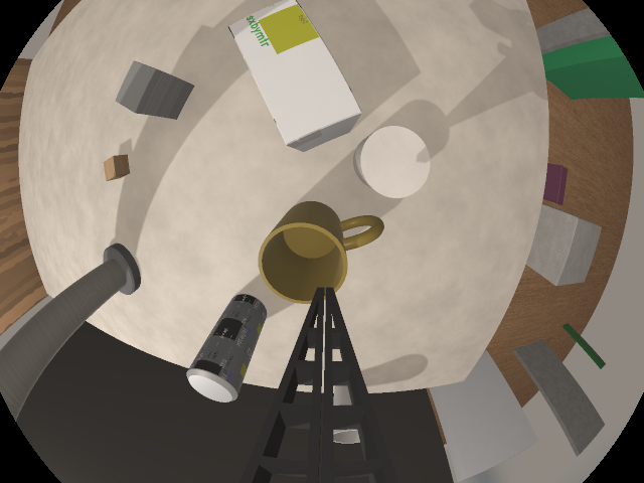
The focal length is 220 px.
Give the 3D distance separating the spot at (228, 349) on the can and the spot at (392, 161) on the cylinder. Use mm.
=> Measured point to point, the spot at (228, 349) on the can and the spot at (392, 161) on the cylinder are 220 mm apart.
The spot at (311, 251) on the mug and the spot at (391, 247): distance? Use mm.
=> As the crow flies, the spot at (311, 251) on the mug to the spot at (391, 247) is 91 mm.
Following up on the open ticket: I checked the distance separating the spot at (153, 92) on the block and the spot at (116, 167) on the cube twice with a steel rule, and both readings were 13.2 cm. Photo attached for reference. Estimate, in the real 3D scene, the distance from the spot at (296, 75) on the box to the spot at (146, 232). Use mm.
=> The distance from the spot at (296, 75) on the box to the spot at (146, 232) is 288 mm.
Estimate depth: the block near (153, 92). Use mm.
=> The depth of the block near (153, 92) is 132 mm.
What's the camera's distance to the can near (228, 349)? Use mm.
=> The can near (228, 349) sits 180 mm from the camera.
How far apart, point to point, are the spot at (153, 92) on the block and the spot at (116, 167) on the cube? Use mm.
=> Taking depth into account, the spot at (153, 92) on the block and the spot at (116, 167) on the cube are 132 mm apart.
